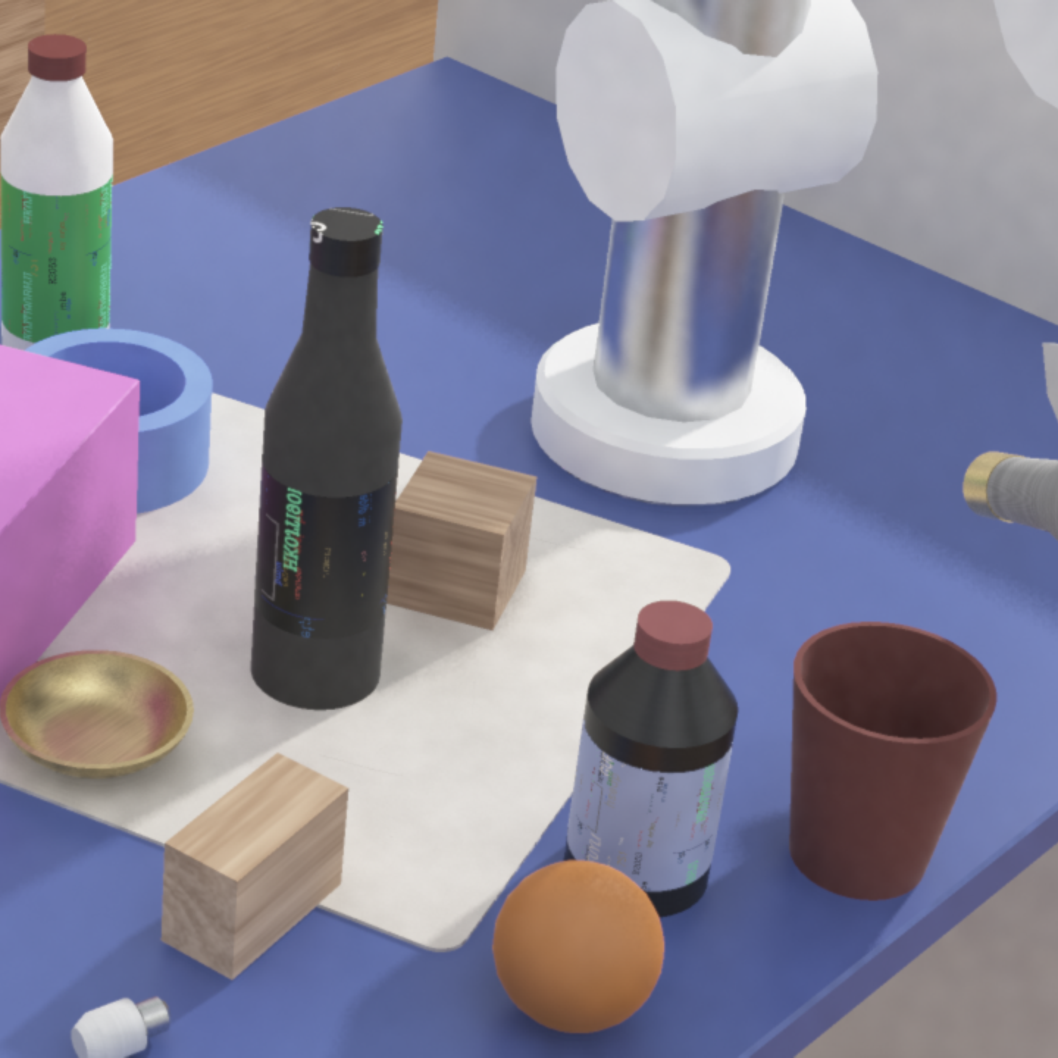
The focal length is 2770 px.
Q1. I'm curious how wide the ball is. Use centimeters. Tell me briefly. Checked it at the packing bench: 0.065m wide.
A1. 6.5 centimeters

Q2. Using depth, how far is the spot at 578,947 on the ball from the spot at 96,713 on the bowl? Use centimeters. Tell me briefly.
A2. It comes to 27.9 centimeters.

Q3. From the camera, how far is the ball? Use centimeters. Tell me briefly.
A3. The camera is 104.4 centimeters from the ball.

